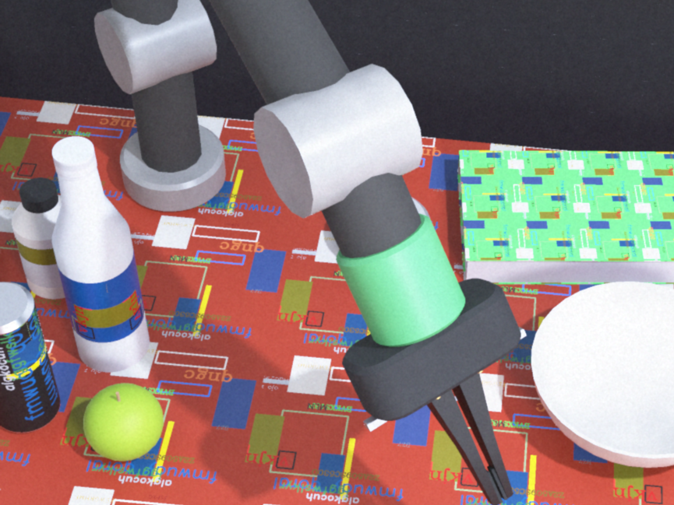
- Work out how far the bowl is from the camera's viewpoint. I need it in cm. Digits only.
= 122.3
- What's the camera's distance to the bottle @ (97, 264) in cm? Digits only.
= 109.3
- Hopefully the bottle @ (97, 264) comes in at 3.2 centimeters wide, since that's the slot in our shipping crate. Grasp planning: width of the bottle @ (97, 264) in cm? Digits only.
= 5.8
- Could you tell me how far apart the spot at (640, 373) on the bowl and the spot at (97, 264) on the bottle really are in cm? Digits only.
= 46.6
